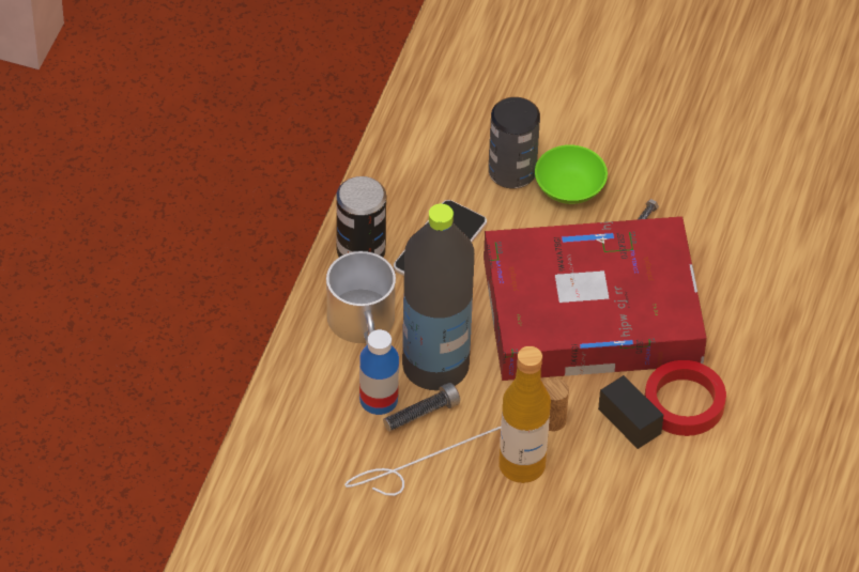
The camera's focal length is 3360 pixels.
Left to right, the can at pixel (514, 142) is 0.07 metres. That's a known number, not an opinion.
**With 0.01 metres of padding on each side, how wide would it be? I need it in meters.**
0.09 metres

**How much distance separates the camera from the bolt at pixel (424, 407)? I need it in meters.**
approx. 4.81 metres

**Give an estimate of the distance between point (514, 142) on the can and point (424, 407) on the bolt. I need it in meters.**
approx. 0.45 metres

